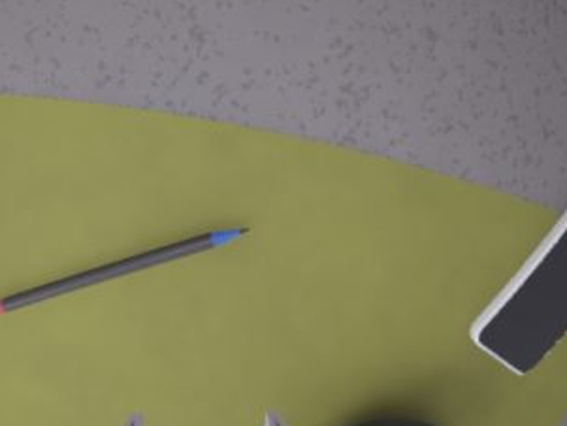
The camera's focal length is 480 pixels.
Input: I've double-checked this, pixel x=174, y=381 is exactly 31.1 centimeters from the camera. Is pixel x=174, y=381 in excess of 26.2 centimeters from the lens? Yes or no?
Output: Yes.
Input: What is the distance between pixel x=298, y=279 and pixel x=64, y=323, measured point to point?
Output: 15.4 centimeters.
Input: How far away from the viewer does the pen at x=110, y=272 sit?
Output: 26.1 centimeters.
